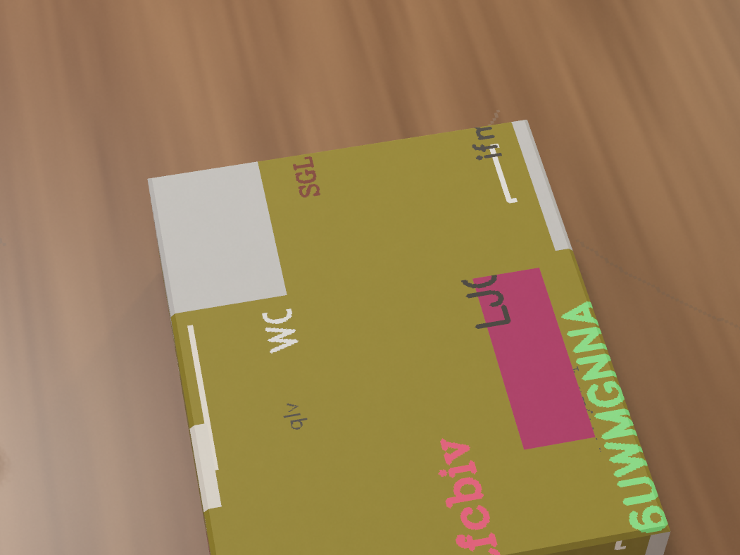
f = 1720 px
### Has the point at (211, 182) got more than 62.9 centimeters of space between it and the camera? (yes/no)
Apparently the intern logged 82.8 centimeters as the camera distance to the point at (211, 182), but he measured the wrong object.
no

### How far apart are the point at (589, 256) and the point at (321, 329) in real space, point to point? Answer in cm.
7 centimeters

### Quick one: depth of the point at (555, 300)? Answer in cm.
29.6 centimeters

